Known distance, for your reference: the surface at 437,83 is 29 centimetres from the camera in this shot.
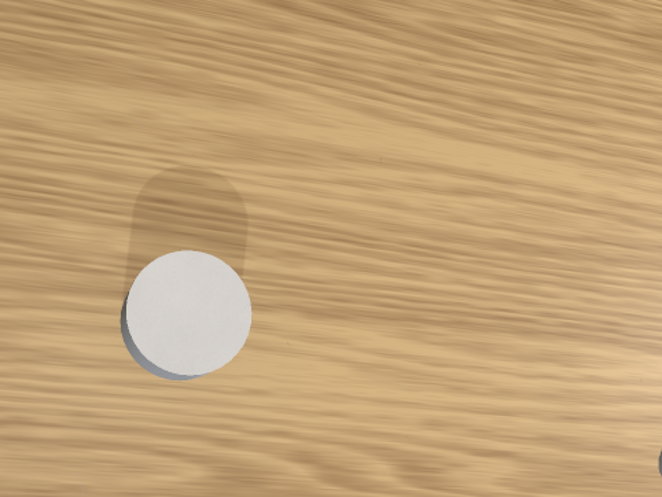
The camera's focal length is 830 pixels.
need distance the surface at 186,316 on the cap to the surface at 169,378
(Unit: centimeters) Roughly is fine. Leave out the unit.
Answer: 2
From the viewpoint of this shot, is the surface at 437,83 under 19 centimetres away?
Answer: no
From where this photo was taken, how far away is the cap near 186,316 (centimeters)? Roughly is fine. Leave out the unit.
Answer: 22
